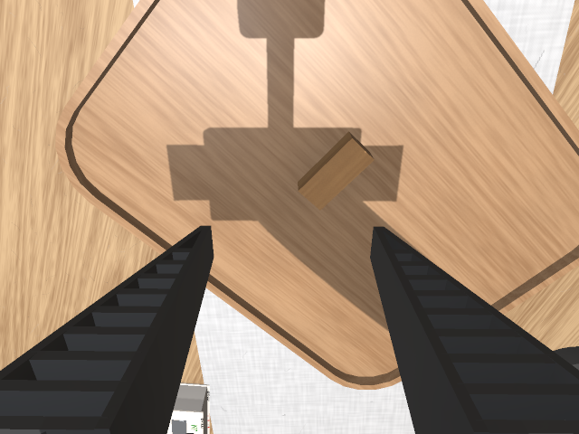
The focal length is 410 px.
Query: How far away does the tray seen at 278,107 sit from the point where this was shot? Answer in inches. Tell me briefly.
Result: About 9.7 inches.
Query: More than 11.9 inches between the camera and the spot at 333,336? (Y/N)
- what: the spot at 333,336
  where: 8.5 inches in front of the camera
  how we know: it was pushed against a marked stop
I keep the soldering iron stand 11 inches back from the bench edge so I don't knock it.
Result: N.
